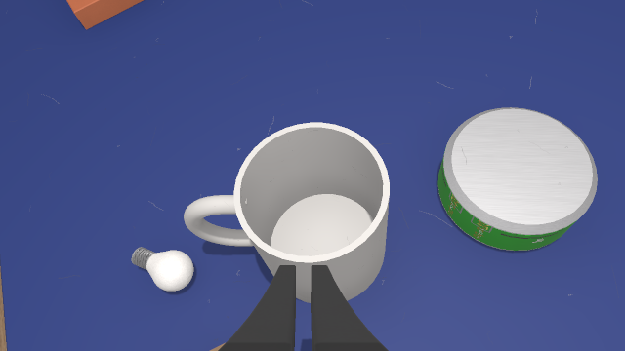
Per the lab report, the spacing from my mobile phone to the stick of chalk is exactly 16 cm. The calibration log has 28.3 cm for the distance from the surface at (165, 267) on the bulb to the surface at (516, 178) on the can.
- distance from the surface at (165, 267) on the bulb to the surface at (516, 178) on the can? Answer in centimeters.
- 28.3 cm
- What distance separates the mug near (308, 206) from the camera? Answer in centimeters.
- roughly 41.3 cm
